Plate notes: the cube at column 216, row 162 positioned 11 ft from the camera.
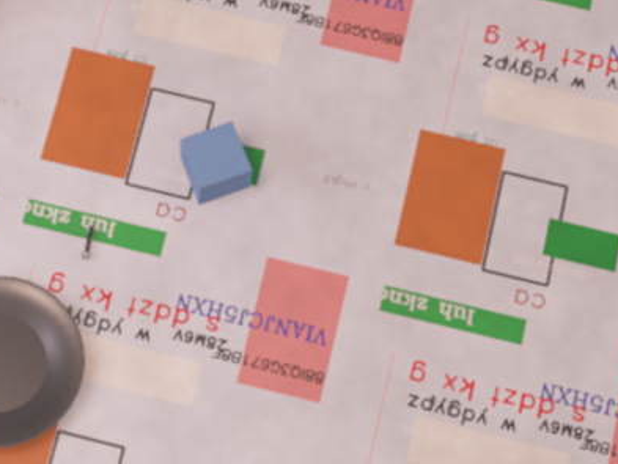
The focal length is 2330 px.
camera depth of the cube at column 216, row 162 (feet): 11
